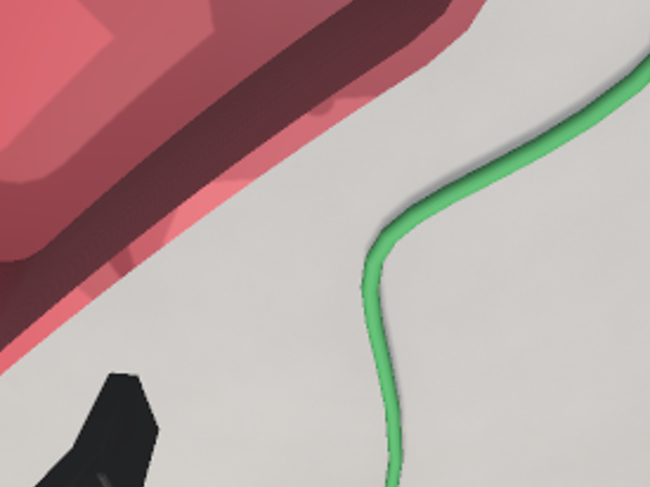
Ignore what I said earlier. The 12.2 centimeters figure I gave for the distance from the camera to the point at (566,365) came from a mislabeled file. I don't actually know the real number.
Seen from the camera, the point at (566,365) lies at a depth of 20.7 centimeters.
